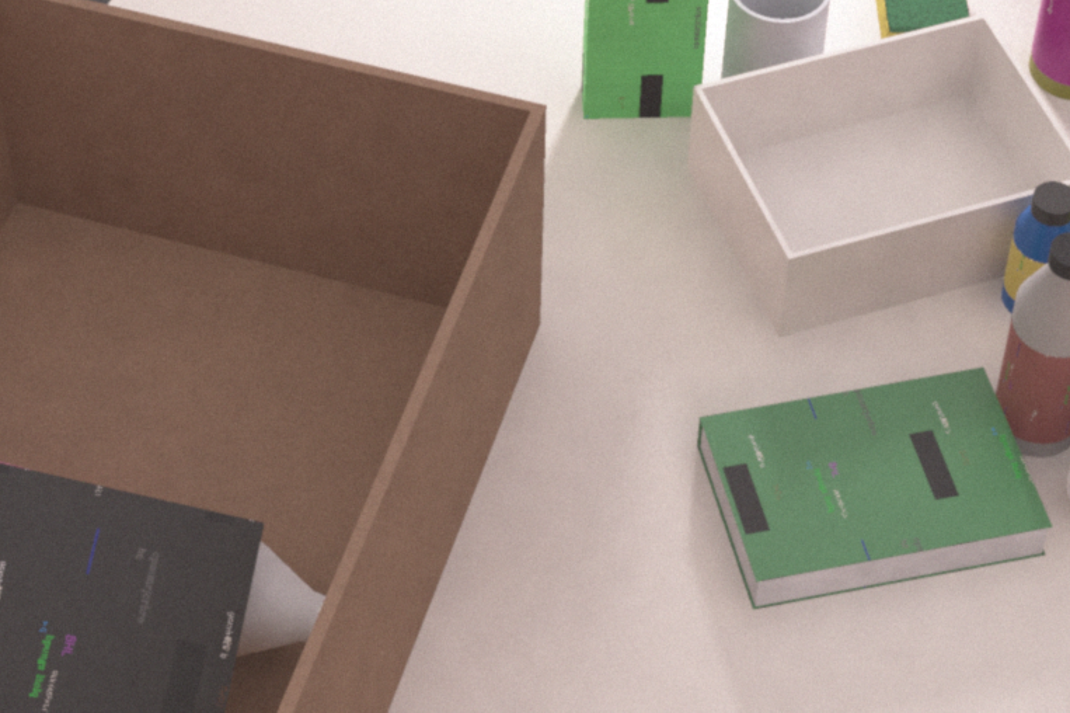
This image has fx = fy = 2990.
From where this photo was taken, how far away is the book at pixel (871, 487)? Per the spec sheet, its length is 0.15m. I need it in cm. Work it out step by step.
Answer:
True size = 15.0 cm (your figure)
Edge pixels: (721, 514), (1023, 458)
Apparent size = √((1023 - 721)² + (514 - 458)²) = 307 px
Distance = focal length × true size / apparent size = 2990 × 15.0 / 307 = 146.1 cm
